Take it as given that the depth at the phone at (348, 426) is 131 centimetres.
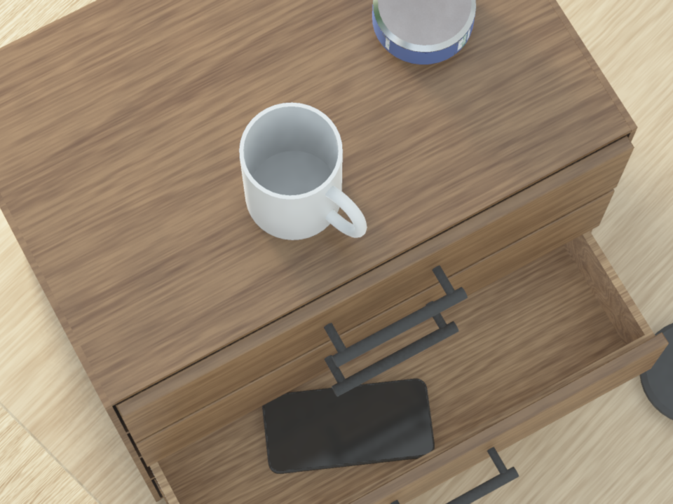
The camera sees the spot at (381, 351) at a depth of 133 centimetres.
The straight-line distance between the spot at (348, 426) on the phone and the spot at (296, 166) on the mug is 27 centimetres.
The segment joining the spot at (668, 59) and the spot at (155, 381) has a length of 61 centimetres.
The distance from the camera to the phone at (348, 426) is 131 centimetres.
